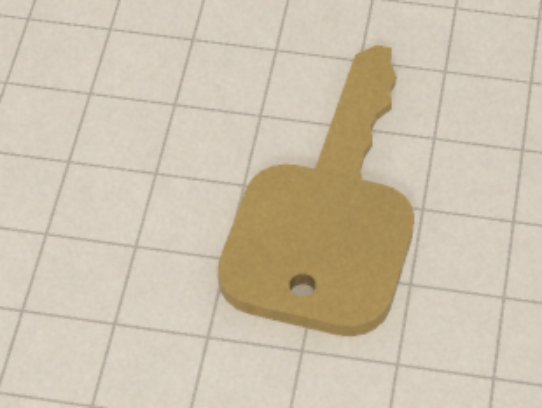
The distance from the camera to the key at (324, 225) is 28.4 cm.
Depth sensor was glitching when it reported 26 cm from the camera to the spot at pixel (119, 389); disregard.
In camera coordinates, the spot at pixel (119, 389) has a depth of 27.2 cm.
